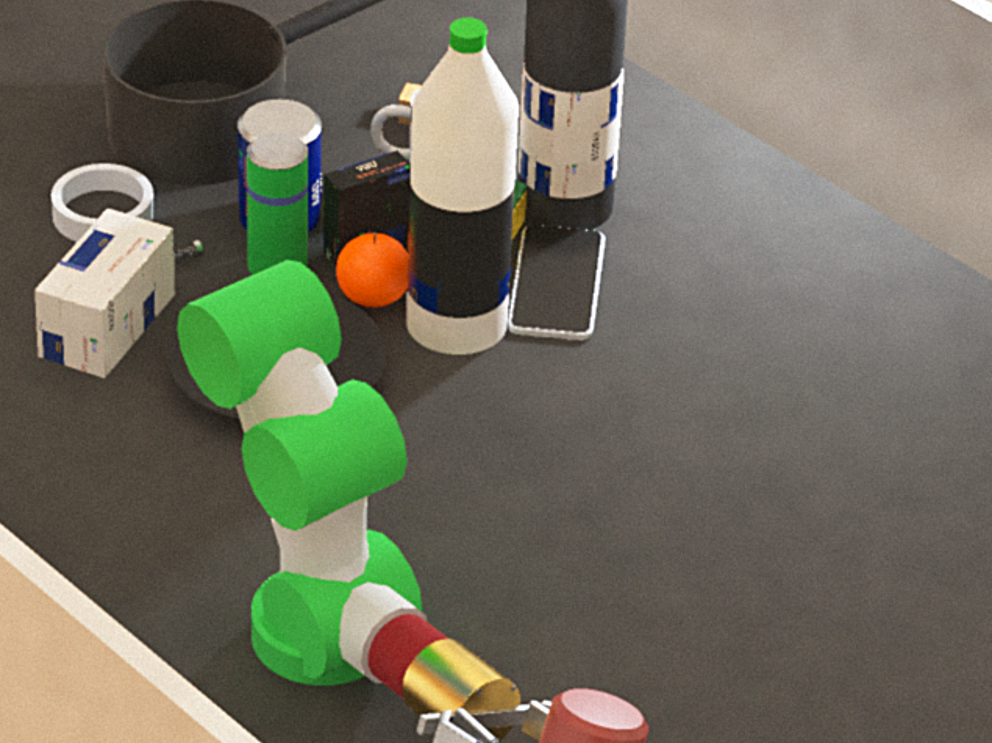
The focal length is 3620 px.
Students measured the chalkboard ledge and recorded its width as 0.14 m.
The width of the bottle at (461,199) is 0.09 m.
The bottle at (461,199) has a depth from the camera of 3.03 m.
